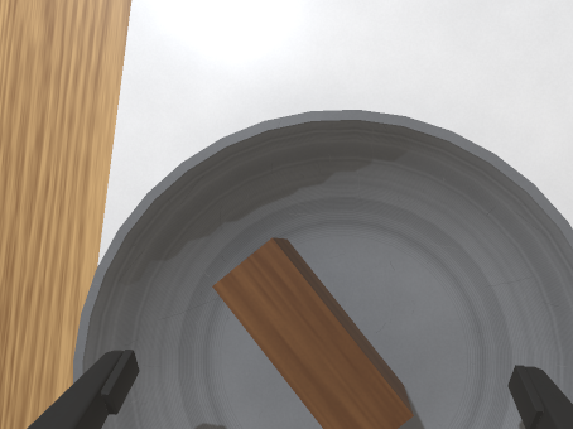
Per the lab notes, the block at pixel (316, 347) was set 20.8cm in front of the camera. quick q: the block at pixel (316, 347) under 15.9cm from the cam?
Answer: No
